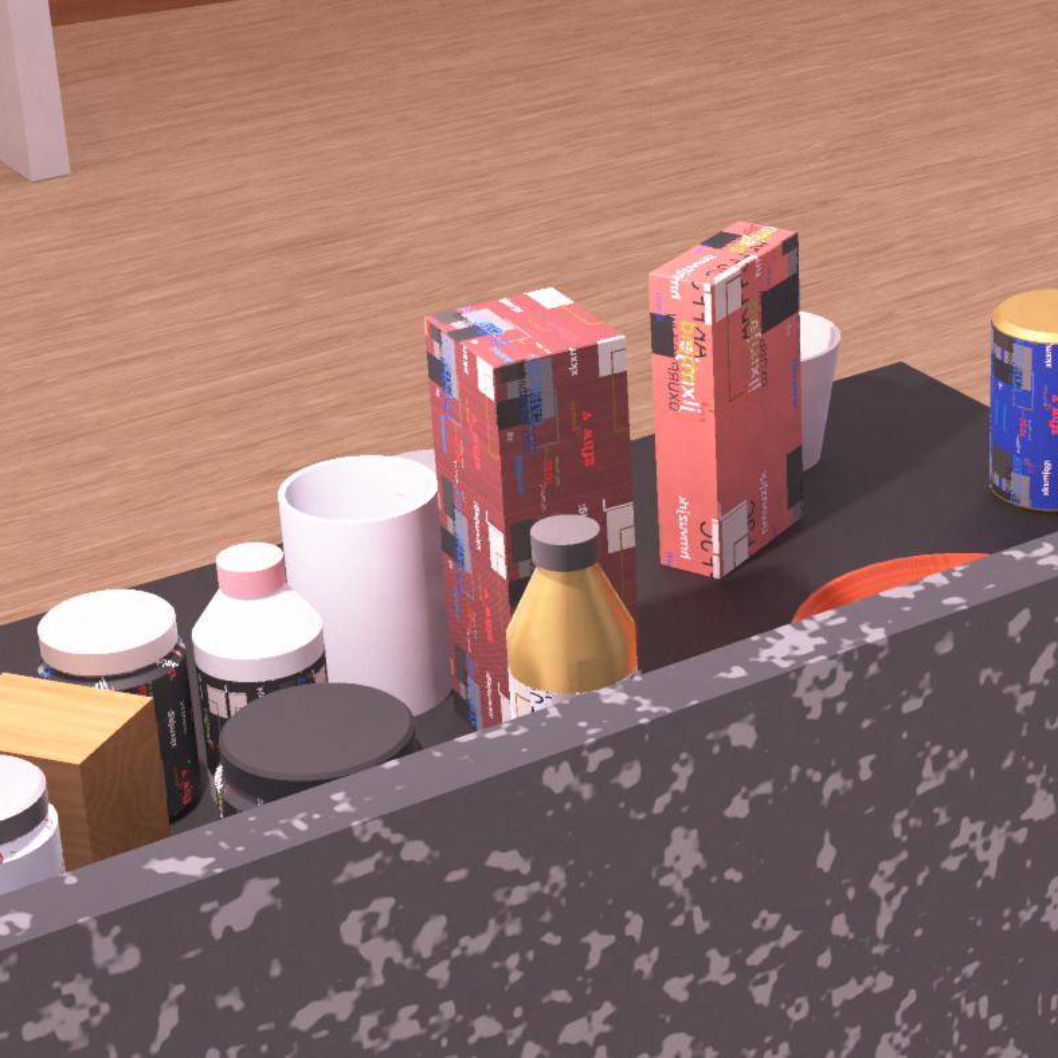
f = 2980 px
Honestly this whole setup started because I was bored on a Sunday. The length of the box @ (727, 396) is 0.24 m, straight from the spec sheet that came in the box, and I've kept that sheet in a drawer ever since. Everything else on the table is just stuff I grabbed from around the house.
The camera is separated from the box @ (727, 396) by 2.06 m.
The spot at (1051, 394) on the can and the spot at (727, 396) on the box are 0.25 m apart.
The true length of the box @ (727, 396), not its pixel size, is 0.24 m.
